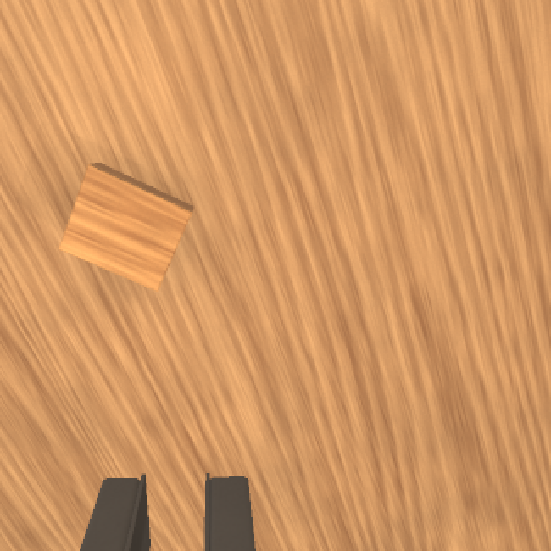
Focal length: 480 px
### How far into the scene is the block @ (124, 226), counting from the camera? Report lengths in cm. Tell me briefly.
I'd estimate 19.4 centimeters.

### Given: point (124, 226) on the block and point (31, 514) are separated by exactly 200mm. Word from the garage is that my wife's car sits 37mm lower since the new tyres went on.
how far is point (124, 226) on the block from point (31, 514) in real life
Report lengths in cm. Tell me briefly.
I get 20 centimeters.

